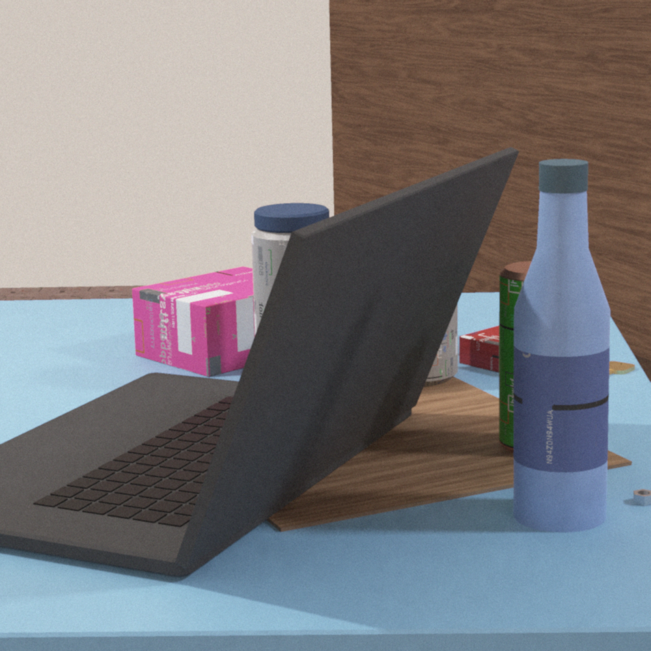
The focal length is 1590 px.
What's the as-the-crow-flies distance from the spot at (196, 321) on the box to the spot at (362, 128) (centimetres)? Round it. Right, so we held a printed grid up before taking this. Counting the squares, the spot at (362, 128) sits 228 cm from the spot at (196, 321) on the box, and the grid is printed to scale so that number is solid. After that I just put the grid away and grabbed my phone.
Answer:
228 cm.
